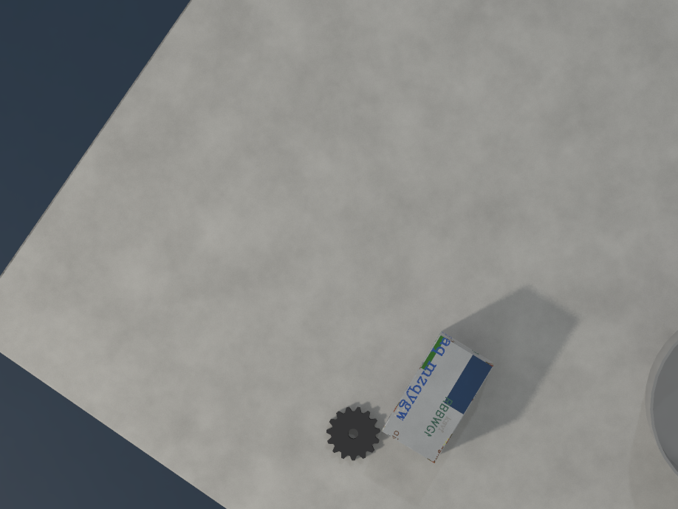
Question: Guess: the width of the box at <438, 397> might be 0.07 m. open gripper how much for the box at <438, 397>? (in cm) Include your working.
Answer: Distance from the camera: about 251.4 cm
Endpoints: (411, 381), (464, 413)
Span in pixels = sqrt((464 - 411)^2 + (413 - 381)^2) = 62 px
Focal length: about 2440 px
True span = distance from the camera * span in pixels / focal length = 251.4 * 62 / 2440 = 6.4 cm
